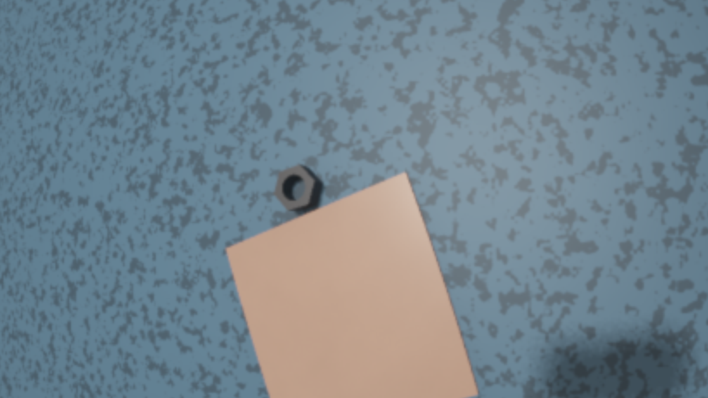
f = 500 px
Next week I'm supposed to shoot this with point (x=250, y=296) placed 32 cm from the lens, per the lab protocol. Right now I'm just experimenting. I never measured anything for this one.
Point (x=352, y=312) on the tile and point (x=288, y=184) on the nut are 6.8 cm apart.
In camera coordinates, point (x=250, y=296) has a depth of 24.1 cm.
